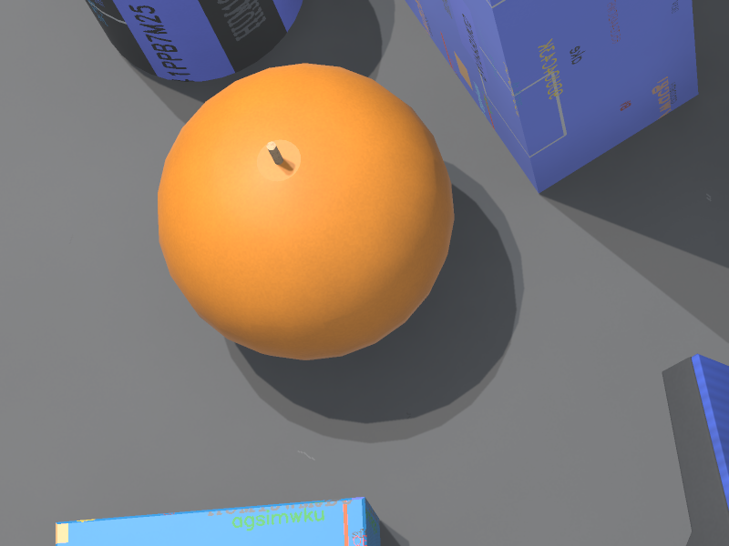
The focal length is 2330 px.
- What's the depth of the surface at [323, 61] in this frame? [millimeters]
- Its depth is about 721 mm.
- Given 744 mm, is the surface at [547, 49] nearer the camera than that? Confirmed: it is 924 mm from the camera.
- No
